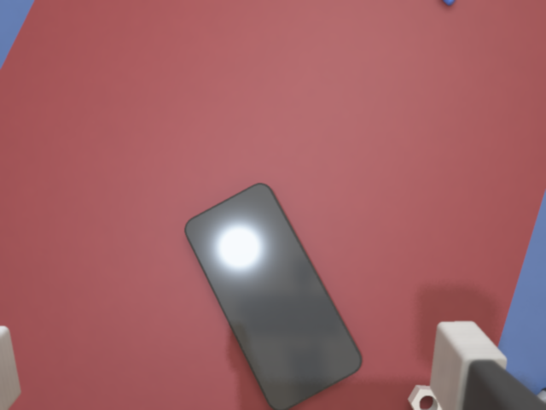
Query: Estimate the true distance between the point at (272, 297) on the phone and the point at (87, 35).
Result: Approx. 26.6 cm
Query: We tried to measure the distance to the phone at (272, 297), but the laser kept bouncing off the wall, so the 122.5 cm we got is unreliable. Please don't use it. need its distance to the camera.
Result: Approx. 29.5 cm
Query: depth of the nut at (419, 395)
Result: Approx. 27.6 cm
